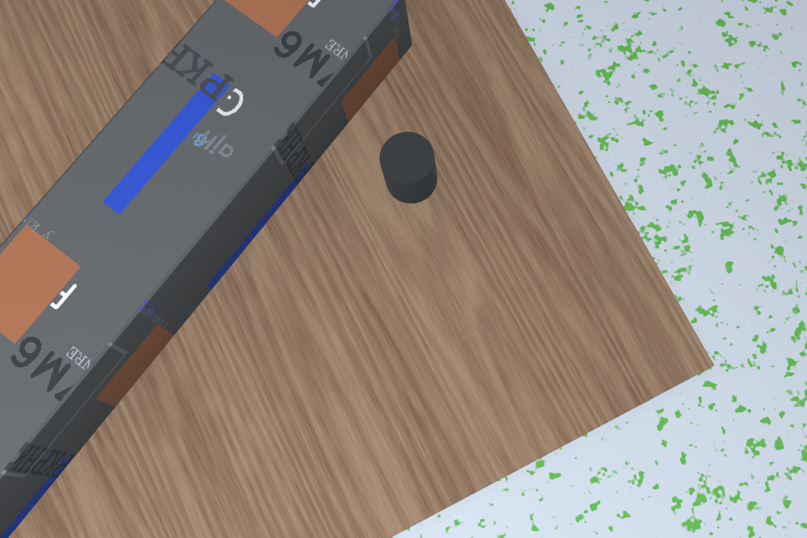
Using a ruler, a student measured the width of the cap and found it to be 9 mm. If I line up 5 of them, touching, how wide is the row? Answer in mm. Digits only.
45
